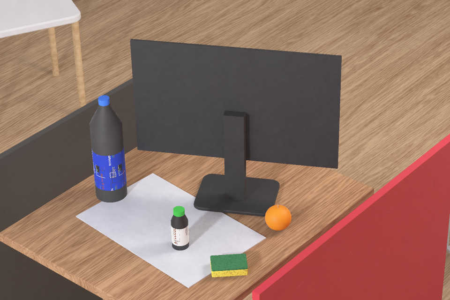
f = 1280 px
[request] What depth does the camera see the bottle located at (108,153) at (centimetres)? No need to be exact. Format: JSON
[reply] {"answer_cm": 347}
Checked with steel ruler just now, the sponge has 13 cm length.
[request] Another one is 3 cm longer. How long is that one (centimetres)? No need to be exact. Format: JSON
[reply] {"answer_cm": 16}
